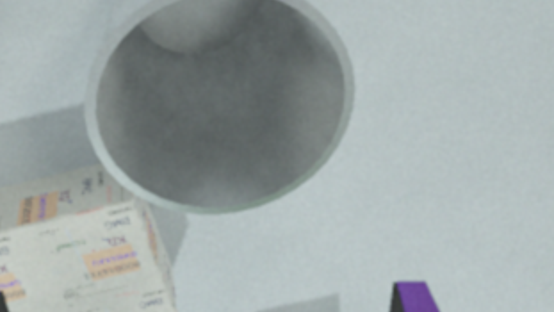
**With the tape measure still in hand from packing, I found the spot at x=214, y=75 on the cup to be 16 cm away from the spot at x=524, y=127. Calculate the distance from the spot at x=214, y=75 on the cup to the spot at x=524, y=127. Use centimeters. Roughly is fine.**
16 cm

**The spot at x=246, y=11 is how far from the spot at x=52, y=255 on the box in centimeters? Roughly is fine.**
13 cm

